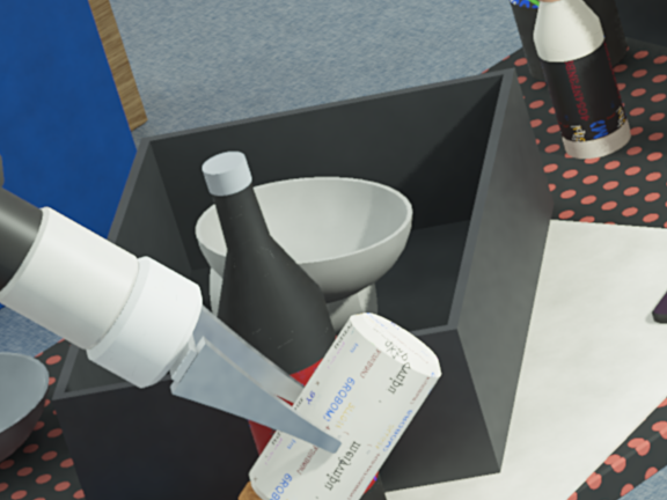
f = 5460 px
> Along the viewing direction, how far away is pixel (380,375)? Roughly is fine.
Depth: 3.6 metres.
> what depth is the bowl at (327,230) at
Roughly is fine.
Roughly 4.1 metres.
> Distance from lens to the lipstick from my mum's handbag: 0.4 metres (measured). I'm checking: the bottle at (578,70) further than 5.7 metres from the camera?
No.
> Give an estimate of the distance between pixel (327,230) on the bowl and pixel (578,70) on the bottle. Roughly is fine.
My estimate is 0.3 metres.
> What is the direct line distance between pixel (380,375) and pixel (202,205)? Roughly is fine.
I'd say 0.7 metres.
